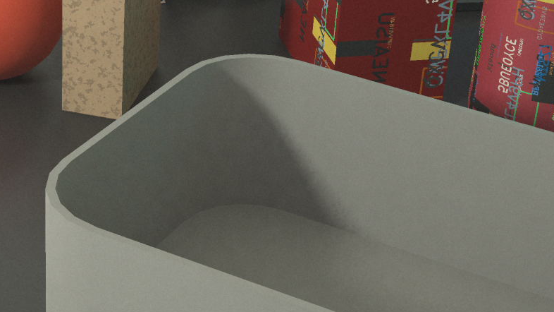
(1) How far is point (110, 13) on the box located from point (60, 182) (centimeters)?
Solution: 18.6 cm
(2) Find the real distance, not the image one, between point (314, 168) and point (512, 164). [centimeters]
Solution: 9.1 cm
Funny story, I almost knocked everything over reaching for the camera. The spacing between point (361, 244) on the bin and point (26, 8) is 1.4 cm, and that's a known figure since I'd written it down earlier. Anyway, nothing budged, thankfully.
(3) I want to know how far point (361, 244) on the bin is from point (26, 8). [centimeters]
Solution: Roughly 21 cm. The 1.4 cm figure must have the wrong number or unit.
